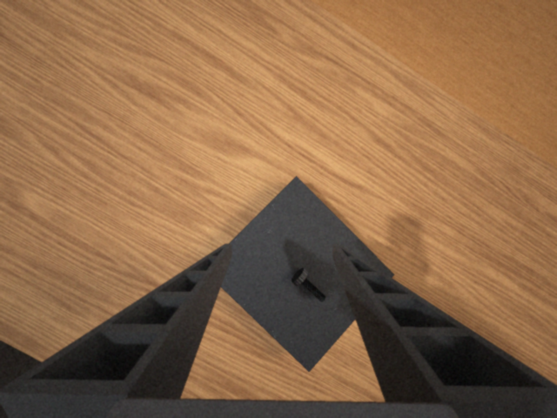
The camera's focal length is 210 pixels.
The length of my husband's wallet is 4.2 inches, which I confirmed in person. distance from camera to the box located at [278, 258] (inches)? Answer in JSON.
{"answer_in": 9}

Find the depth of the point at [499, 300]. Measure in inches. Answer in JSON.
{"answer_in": 11.8}

